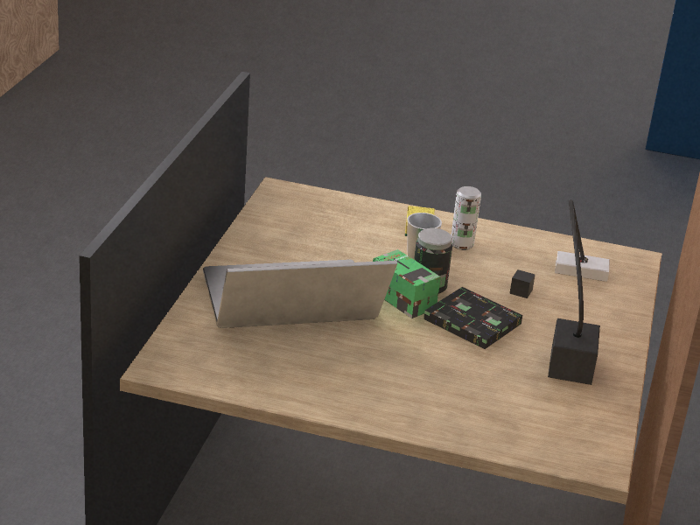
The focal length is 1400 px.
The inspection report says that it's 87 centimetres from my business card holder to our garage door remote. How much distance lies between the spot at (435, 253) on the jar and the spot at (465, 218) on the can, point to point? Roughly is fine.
The distance is about 21 centimetres.
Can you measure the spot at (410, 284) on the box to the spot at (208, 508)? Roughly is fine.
Looks like 82 centimetres.
